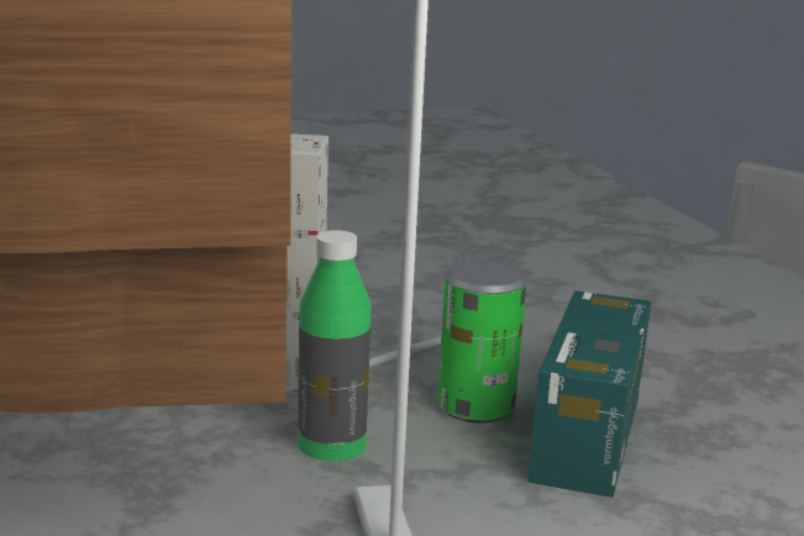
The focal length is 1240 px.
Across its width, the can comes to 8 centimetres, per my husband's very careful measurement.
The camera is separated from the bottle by 117 centimetres.
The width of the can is 8 centimetres.
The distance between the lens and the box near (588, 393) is 113 centimetres.
